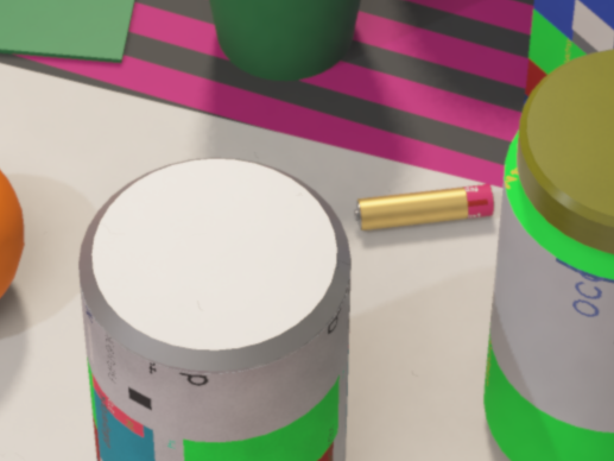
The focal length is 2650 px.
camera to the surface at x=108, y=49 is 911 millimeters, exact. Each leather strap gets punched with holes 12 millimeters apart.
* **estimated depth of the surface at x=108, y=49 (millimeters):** 911
